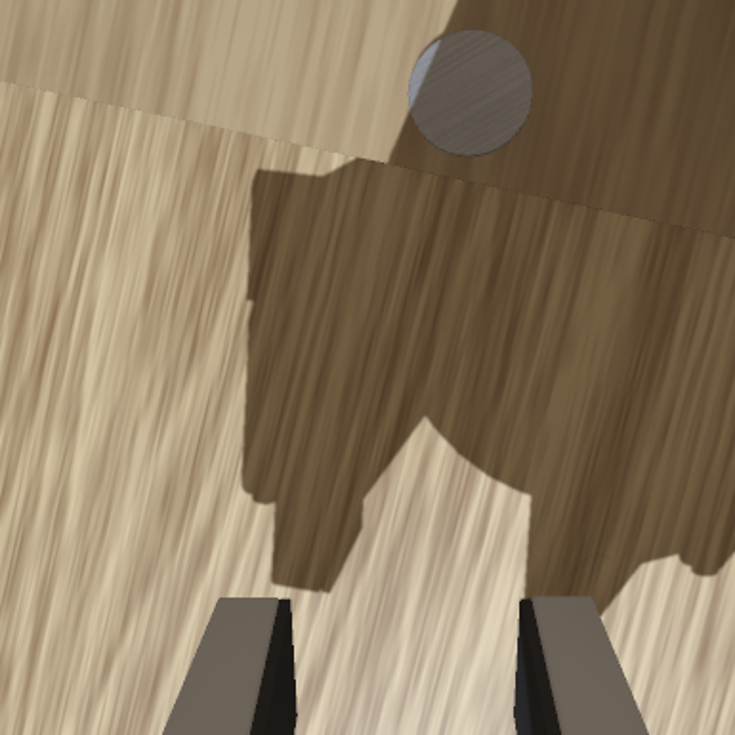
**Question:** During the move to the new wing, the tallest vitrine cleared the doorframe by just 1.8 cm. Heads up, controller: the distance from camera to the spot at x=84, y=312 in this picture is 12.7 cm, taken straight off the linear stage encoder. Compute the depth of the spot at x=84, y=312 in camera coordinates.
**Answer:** 12.7 cm

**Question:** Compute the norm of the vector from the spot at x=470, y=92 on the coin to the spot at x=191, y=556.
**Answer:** 7.8 cm

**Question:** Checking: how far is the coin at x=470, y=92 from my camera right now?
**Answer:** 11.1 cm

